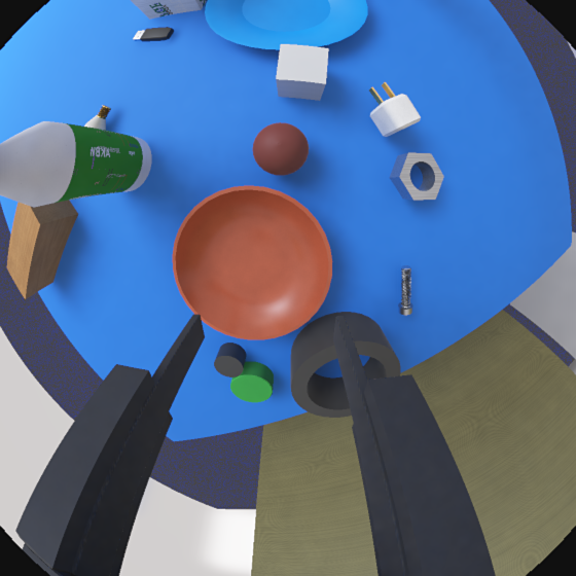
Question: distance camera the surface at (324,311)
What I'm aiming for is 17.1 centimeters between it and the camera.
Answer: ~21.9 centimeters

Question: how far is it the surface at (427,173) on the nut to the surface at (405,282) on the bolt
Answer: ~10 centimeters

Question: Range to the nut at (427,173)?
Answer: ~15.6 centimeters

